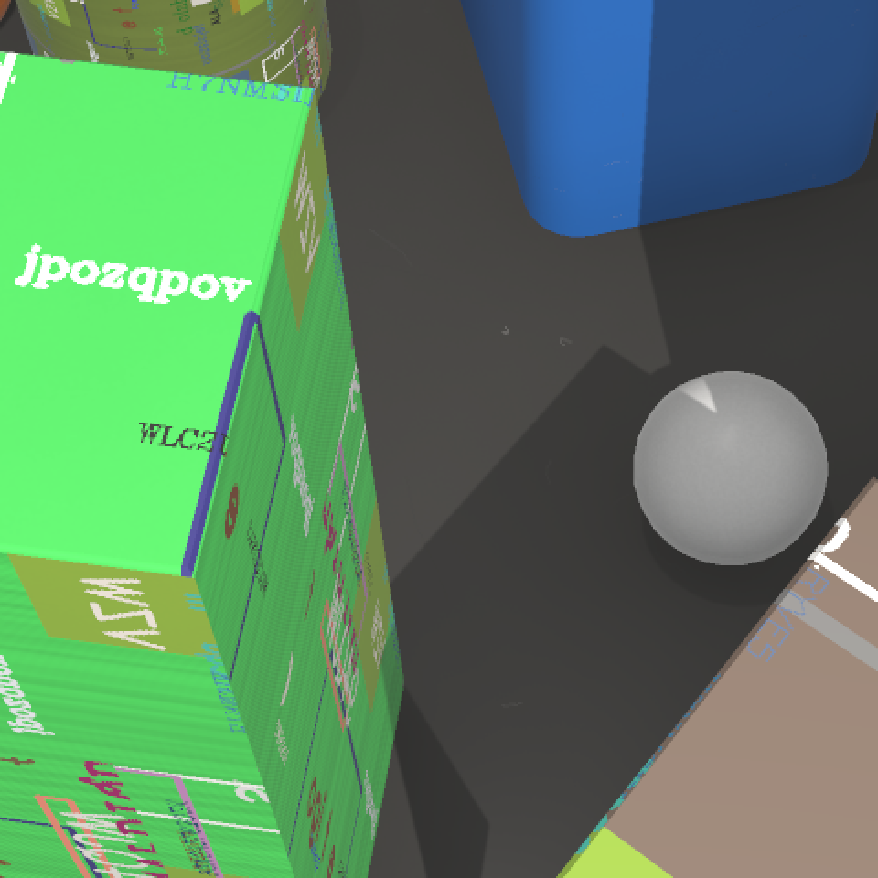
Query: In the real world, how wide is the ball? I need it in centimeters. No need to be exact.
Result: Roughly 4 cm.
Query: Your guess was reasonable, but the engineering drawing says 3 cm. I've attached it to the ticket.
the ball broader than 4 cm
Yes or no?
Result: No
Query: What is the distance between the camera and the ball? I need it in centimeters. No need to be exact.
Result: 32 cm from the camera.
